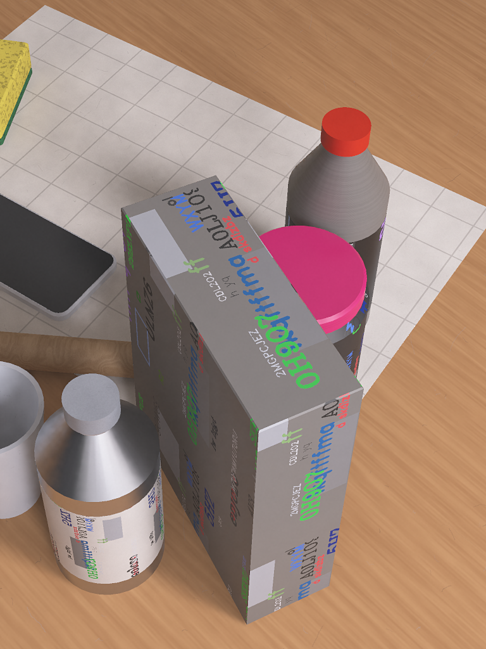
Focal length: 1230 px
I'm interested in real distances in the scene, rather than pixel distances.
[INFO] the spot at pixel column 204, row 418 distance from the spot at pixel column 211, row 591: 15 centimetres
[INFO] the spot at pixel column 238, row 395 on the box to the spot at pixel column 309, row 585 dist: 20 centimetres
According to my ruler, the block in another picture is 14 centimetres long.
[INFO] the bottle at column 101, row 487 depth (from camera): 65 centimetres
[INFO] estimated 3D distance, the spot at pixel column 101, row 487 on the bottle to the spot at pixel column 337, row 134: 26 centimetres
